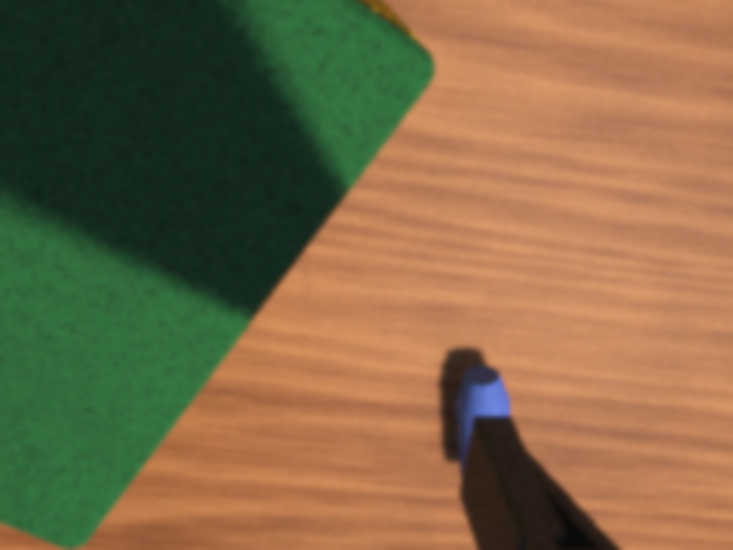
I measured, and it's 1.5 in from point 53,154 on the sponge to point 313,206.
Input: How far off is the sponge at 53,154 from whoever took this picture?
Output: Around 4.7 in
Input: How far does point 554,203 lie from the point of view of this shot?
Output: Around 6.9 in
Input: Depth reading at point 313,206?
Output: Around 5.2 in
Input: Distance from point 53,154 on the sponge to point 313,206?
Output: 1.5 in
